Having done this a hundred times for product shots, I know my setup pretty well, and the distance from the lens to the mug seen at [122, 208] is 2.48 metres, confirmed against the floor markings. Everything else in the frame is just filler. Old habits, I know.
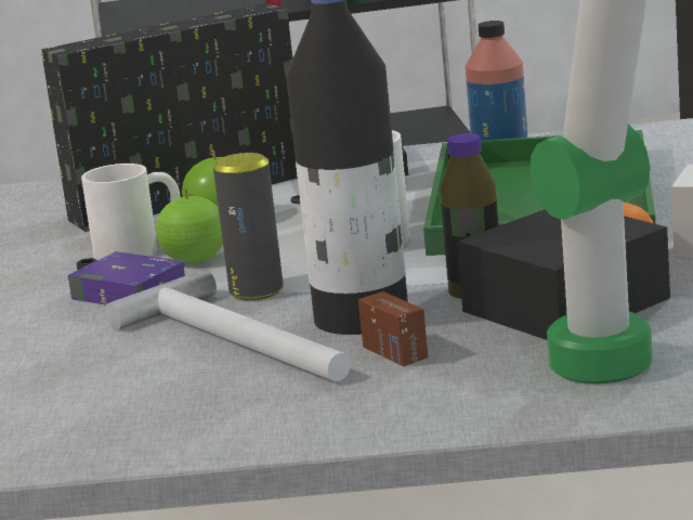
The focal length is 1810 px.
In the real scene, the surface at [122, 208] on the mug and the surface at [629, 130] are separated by 0.83 metres, point to point.
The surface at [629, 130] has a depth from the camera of 1.93 metres.
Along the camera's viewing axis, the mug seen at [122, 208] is 2.48 metres out.
